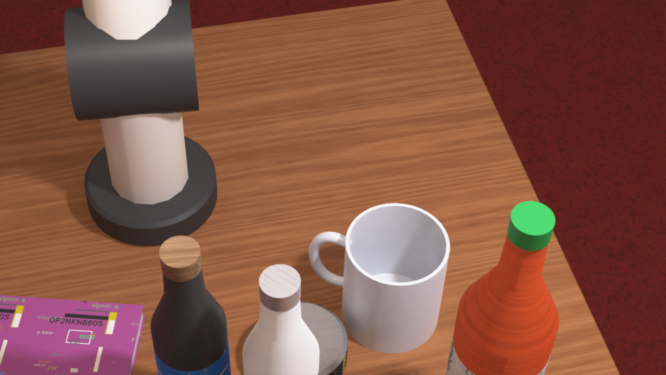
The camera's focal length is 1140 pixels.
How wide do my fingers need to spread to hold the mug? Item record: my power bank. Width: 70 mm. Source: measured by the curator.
Approximately 114 mm.
